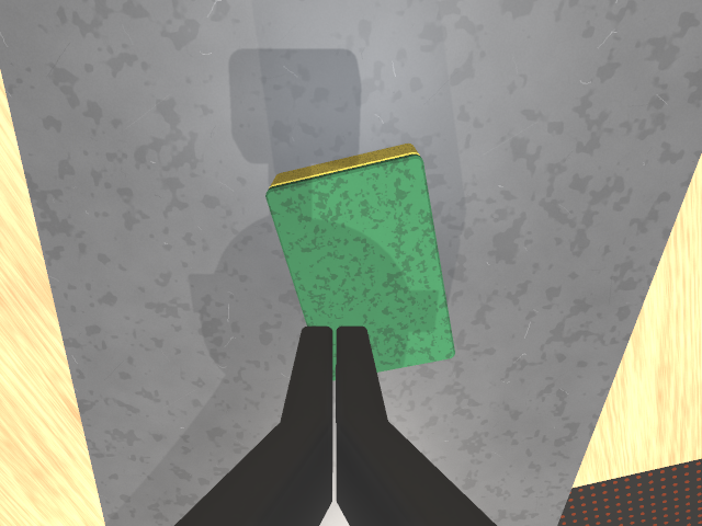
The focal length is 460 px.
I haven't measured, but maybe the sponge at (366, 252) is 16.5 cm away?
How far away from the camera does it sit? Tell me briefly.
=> About 20.9 cm.
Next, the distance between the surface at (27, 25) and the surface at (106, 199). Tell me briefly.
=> My estimate is 7.9 cm.
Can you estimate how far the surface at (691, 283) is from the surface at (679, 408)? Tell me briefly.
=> Around 9 cm, point to point.
